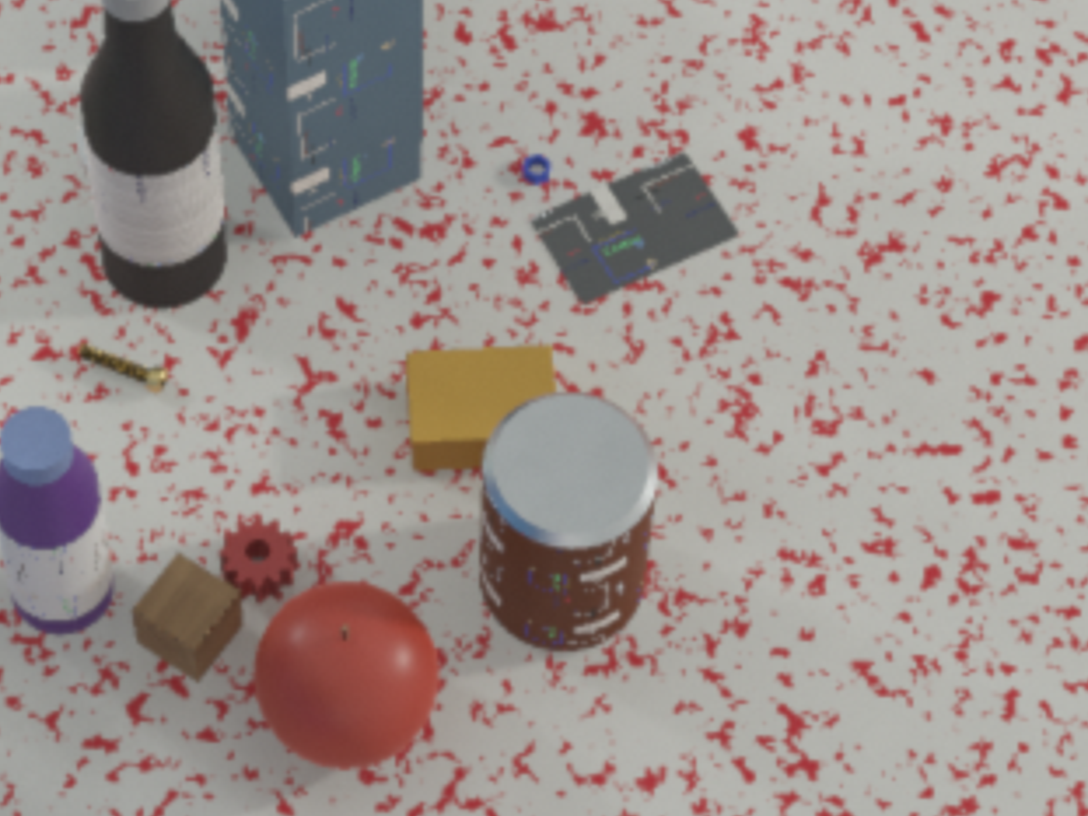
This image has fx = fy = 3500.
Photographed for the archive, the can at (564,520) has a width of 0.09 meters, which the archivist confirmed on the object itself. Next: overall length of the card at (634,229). Around 0.11 meters
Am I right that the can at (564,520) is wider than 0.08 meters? Yes
